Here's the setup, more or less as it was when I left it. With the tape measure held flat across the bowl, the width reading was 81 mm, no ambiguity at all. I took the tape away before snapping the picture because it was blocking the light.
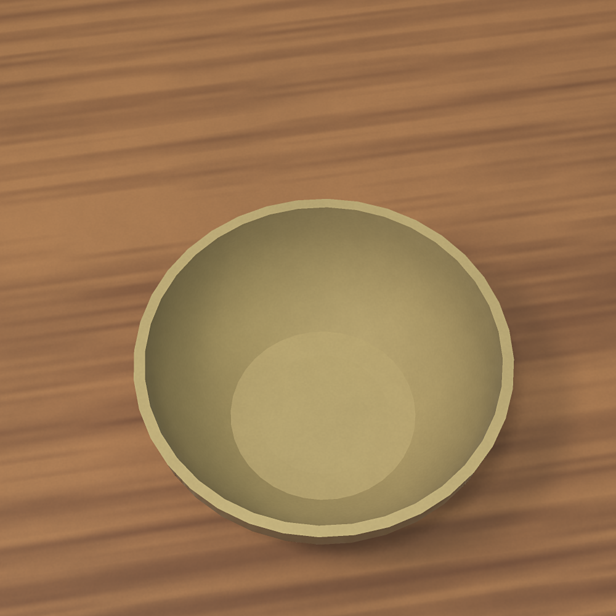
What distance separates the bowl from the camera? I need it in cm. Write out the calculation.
Actual size = 8.1 cm, as given
Endpoints: (170, 469), (477, 270)
Apparent size = √((477 - 170)² + (469 - 270)²) = 366 px
Focal length ≈ 1220 px
Depth = focal length · actual size / apparent size = 1220 · 8.1 / 366 = 27.0 cm
